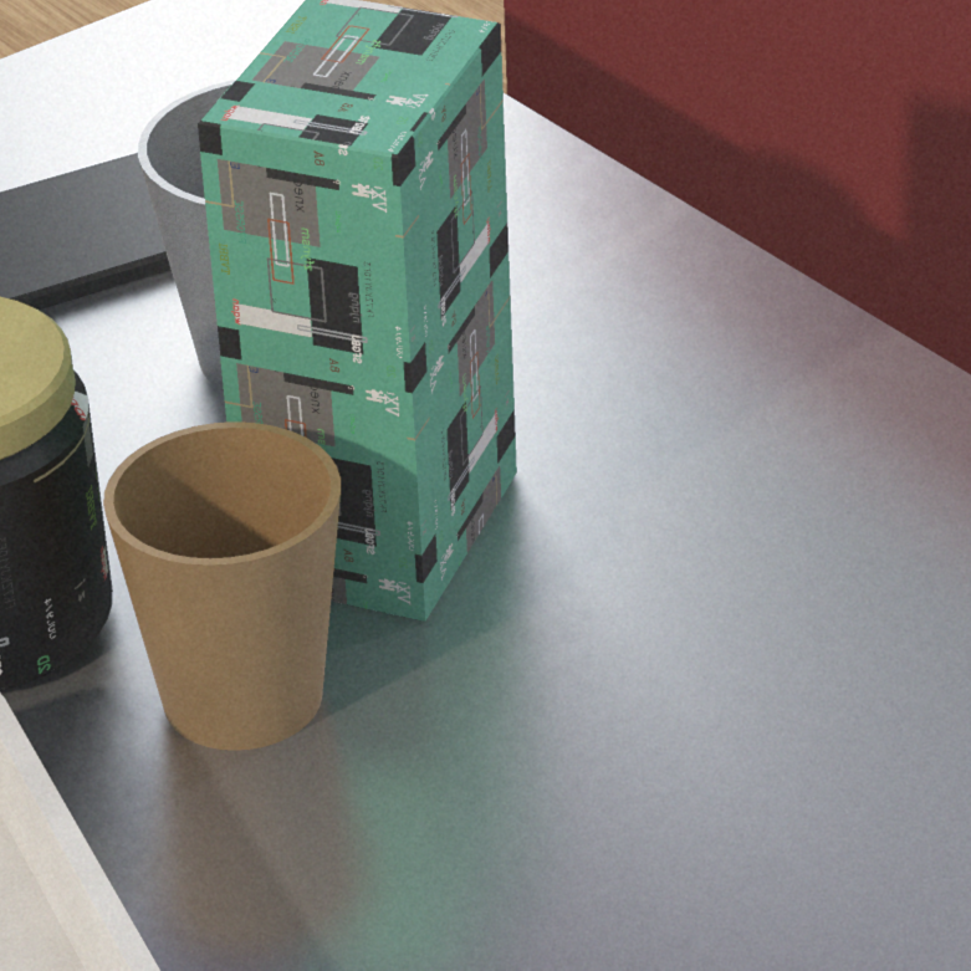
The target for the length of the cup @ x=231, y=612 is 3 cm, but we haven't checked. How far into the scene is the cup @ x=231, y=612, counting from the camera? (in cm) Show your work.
Real size ≈ 9.7 cm
Edge pixels: (201, 426), (293, 734)
Size in the image = sqrt((293 - 201)^2 + (734 - 426)^2) = 321 px
Focal length ≈ 3380 px
Depth = focal length * real size / size in the image = 3380 * 9.7 / 321 = 102.1 cm
